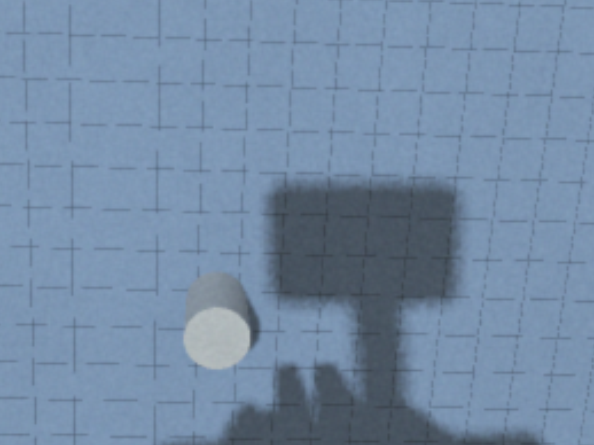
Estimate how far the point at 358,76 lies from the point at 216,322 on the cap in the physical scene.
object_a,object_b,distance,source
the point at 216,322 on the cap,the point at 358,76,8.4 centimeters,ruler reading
8.4 centimeters
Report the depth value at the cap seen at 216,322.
25.3 centimeters
